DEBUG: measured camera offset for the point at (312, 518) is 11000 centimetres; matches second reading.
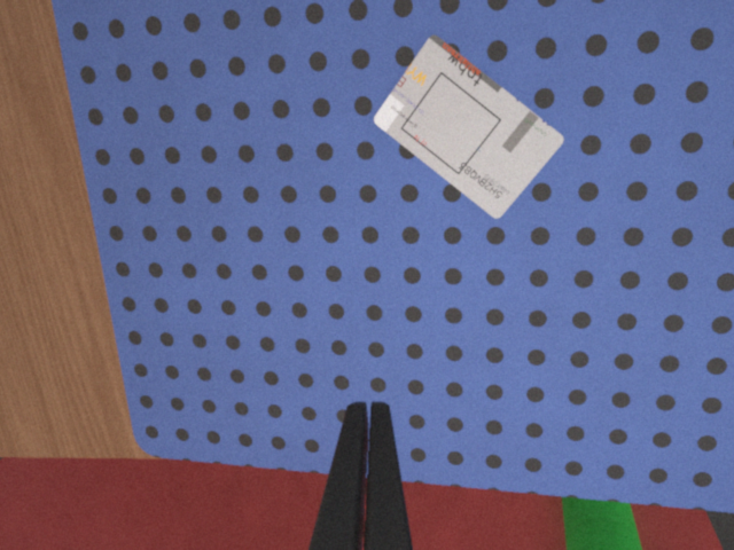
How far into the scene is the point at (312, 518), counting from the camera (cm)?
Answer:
11000 centimetres can't be right. It looks like about 80.6 centimetres.
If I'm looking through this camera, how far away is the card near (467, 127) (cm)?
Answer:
about 29.3 centimetres
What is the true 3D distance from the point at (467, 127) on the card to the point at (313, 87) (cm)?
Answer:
about 8.6 centimetres
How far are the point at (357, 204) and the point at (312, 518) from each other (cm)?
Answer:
about 62.2 centimetres
